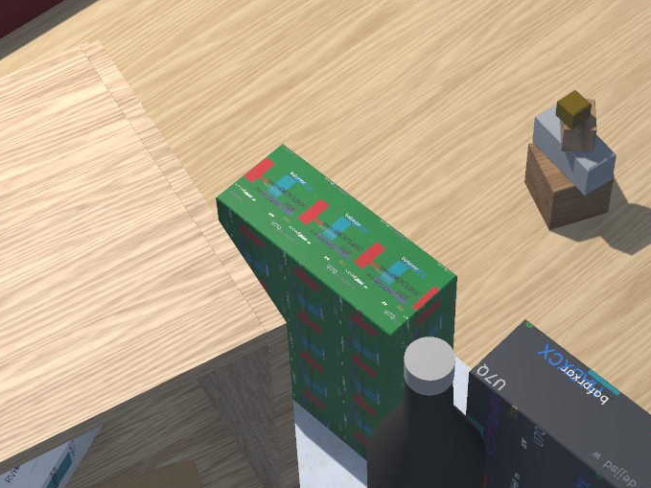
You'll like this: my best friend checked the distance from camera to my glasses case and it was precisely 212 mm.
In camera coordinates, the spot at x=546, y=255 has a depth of 1473 mm.
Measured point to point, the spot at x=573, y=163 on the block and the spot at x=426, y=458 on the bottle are 389 mm apart.
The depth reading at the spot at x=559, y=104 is 1395 mm.
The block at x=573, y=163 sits 1428 mm from the camera.
